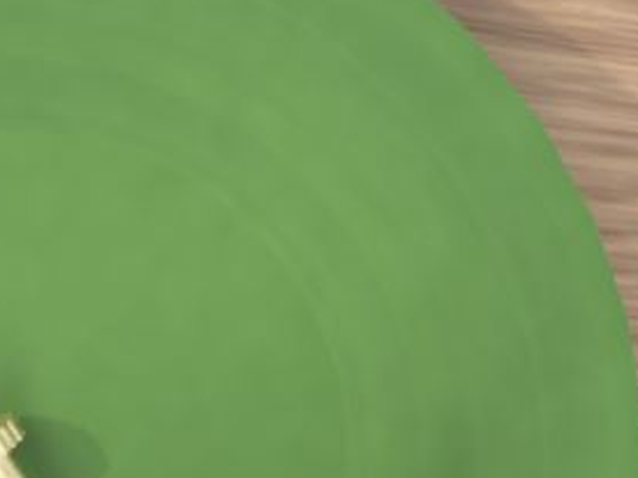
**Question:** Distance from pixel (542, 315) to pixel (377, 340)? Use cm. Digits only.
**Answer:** 2.2

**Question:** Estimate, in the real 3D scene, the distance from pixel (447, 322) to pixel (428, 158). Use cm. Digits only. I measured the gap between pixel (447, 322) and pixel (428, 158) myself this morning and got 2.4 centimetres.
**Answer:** 2.4

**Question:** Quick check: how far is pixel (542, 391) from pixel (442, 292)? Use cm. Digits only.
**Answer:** 1.9

